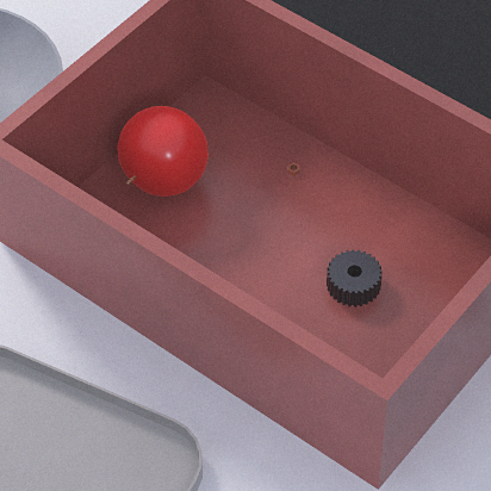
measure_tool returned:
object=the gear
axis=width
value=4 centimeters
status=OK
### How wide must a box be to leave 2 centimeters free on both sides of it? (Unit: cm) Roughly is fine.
8 centimeters.

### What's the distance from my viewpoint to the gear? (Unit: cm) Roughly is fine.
Approx. 118 centimeters.

